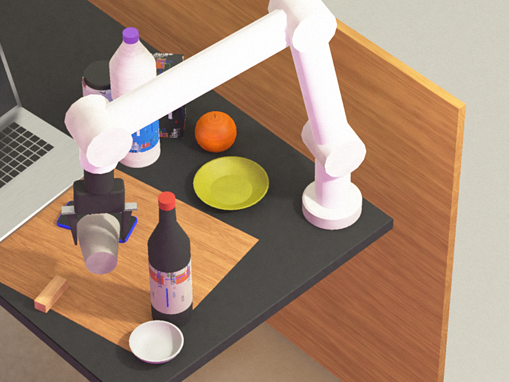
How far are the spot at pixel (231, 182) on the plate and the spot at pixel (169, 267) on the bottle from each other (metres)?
0.42 m
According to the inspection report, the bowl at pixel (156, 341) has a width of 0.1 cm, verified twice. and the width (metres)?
I think there's been a mix-up: it looks like 0.1 m, not 0.1 cm.
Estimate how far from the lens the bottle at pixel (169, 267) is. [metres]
3.94 m
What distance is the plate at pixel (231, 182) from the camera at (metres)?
4.32 m
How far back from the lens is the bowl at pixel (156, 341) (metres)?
4.03 m
